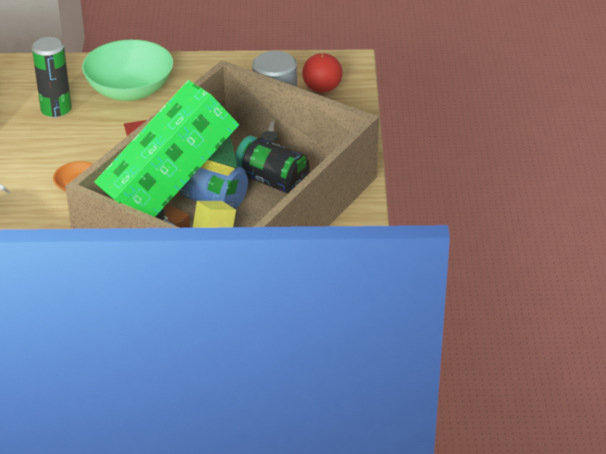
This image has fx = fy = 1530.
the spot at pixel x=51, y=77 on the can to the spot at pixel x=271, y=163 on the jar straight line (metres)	0.43
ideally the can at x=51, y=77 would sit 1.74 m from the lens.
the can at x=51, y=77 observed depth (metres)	2.54
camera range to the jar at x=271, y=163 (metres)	2.39
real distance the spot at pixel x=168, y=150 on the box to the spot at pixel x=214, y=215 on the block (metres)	0.12
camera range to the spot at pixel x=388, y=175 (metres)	3.64
